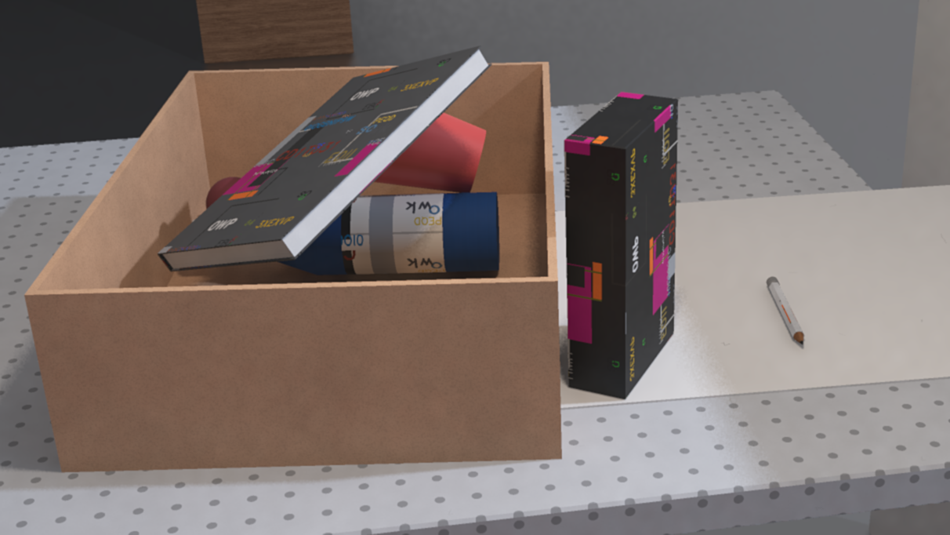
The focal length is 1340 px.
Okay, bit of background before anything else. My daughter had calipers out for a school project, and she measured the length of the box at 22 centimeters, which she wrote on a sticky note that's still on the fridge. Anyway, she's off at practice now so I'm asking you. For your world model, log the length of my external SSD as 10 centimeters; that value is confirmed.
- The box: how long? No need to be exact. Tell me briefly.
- The longest visible dimension of the box is 22 centimeters.
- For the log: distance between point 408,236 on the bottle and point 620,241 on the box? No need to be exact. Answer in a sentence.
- A straight line from point 408,236 on the bottle to point 620,241 on the box would be 26 centimeters long.
